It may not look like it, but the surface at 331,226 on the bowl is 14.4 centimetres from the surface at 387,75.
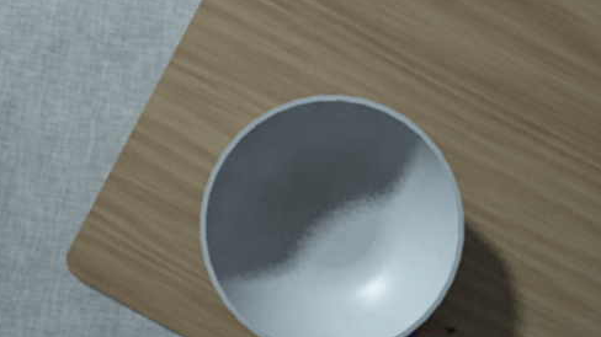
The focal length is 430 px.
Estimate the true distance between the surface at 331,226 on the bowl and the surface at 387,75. Straight line: 14.4 centimetres.
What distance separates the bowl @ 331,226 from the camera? The camera is 37.7 centimetres from the bowl @ 331,226.
